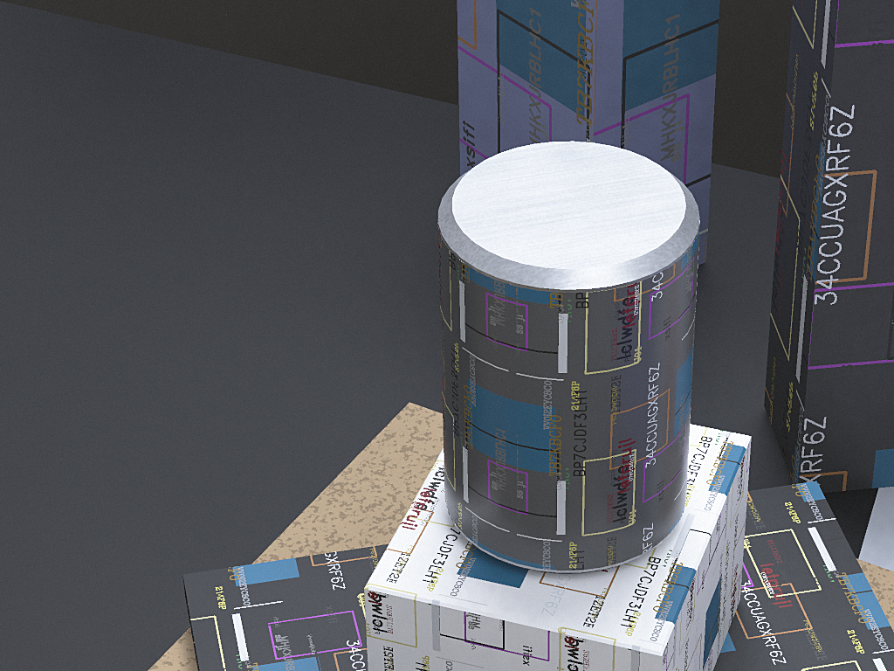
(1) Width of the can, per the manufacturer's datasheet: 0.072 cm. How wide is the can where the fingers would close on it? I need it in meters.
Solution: About 0.072 metres, going by the photo. Is 0.072 cm a typo?
